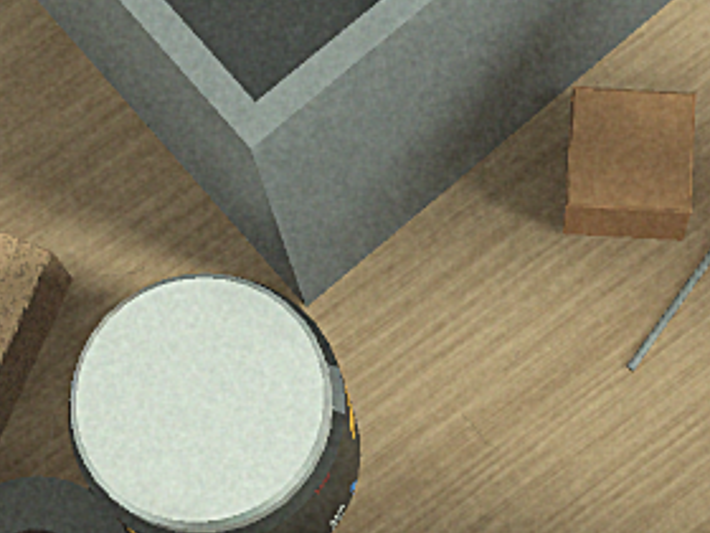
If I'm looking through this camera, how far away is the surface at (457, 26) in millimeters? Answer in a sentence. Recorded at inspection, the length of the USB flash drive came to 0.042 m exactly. In camera coordinates, the surface at (457, 26) has a depth of 810 mm.
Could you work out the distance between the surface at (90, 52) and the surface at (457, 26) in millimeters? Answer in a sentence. The vector from the surface at (90, 52) to the surface at (457, 26) has a length of 208 mm.
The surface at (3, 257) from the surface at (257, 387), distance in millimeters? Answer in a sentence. As the crow flies, the surface at (3, 257) to the surface at (257, 387) is 136 mm.
